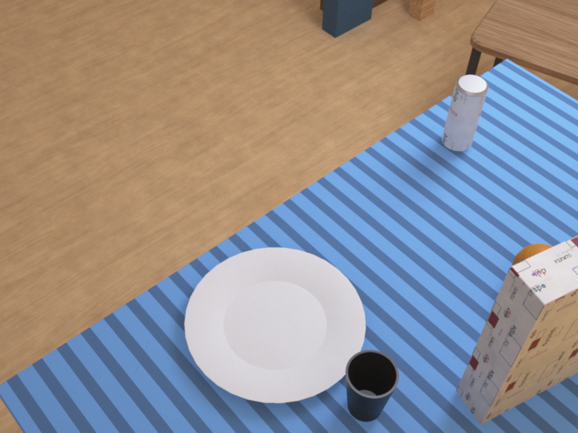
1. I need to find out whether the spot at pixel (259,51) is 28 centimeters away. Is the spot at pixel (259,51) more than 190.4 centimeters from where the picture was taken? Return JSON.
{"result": true}
